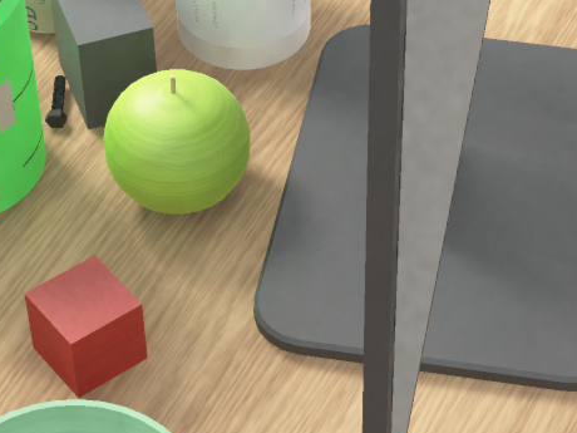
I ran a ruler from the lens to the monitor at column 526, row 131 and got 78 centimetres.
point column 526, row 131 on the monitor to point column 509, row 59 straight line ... 4 centimetres
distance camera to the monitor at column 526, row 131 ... 78 centimetres
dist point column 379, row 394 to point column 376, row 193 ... 7 centimetres
